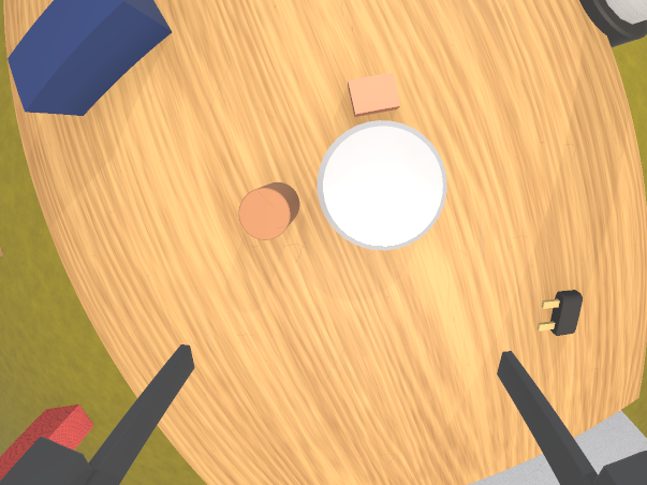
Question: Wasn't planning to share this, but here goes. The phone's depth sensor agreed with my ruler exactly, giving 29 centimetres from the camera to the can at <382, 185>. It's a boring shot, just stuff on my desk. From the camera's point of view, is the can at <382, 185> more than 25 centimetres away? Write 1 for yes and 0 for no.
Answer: 1

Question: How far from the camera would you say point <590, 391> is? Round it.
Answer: 39 centimetres.

